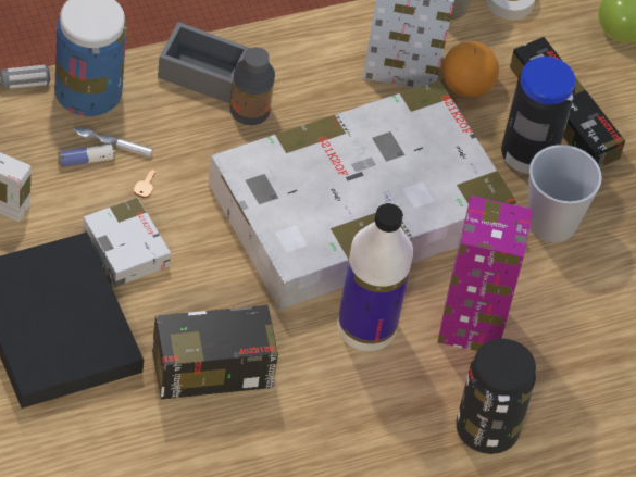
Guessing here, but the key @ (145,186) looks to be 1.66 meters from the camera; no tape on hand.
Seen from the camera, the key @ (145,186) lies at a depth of 3.36 meters.
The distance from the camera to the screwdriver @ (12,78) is 3.41 meters.
